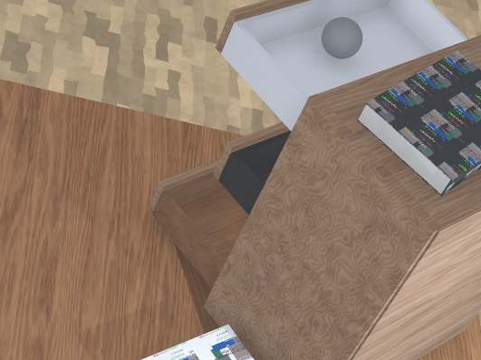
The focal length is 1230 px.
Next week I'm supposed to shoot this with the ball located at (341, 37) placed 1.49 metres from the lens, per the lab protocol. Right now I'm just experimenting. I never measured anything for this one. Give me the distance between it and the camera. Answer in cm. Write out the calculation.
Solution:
True size ~ 6.1 cm
Opposite edges: (327, 52), (356, 23)
Size in the image = sqrt((356 - 327)**2 + (52 - 23)**2) = 41 px
Distance = focal length * true size / size in the image = 1230 * 6.1 / 41 = 183.0 cm
